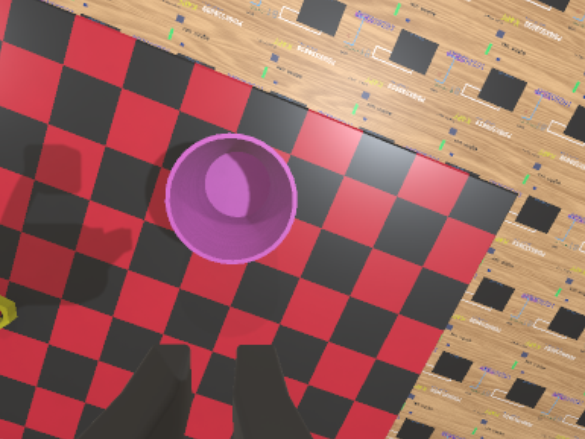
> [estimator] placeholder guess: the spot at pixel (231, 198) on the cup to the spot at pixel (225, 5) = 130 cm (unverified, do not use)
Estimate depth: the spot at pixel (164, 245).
Estimated at 37.6 cm.
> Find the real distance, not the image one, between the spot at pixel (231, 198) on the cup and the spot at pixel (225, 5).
Approximately 94.3 cm.
